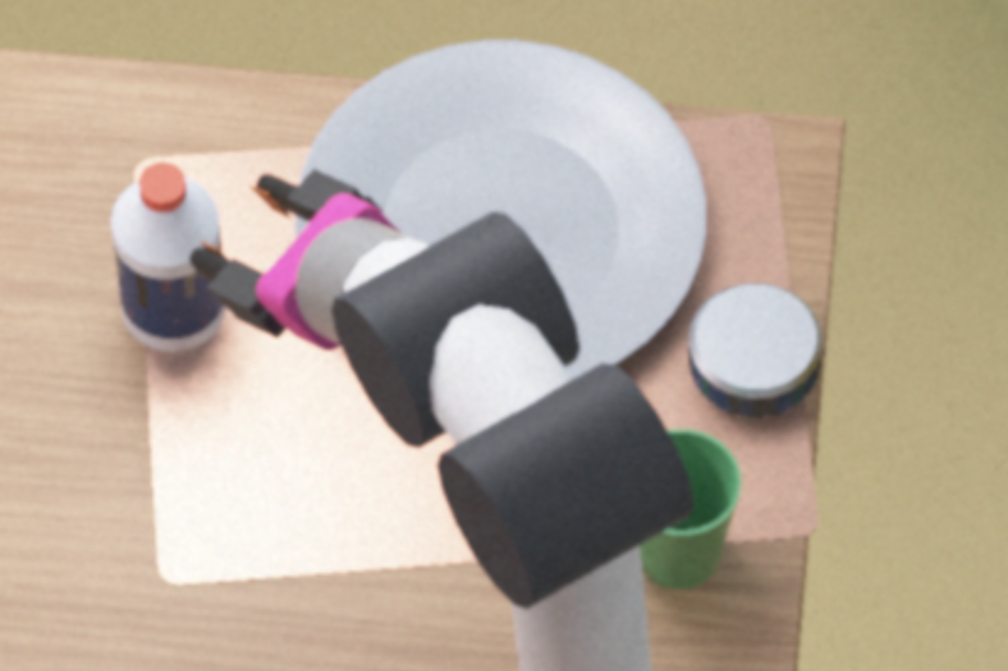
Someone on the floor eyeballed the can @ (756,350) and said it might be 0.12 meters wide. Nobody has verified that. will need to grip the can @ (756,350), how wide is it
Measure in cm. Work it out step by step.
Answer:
Distance from the camera: about 417.3 cm
Edges: (689, 350), (819, 350)
Apparent size = 819 - 689 = 130 px
Focal length: about 6550 px
Real size = distance from the camera * apparent size / focal length = 417.3 * 130 / 6550 = 8.3 cm
